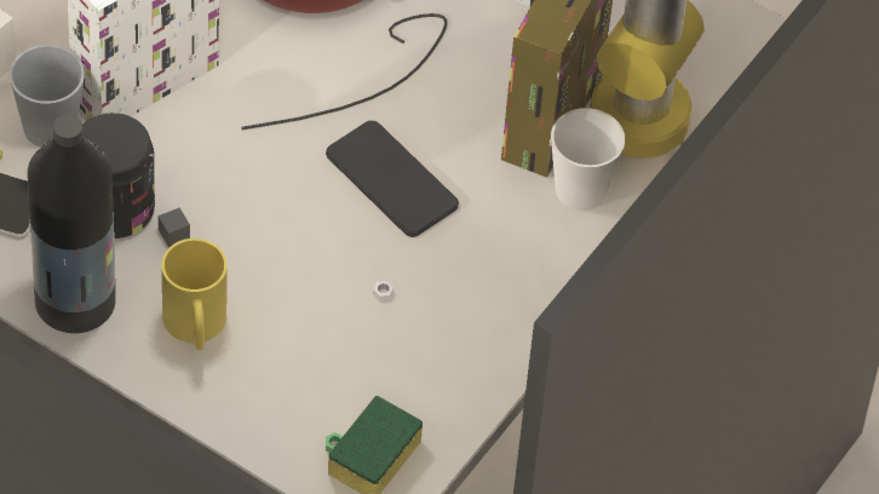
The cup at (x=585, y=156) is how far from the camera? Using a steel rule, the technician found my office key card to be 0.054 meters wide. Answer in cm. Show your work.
Actual size: about 7.1 cm
Edge pixels: (553, 159), (619, 159)
Size in pixels = 619 - 553 = 66 px
Focal length: about 3950 px
Distance = focal length * actual size / size in pixels = 3950 * 7.1 / 66 = 424.9 cm
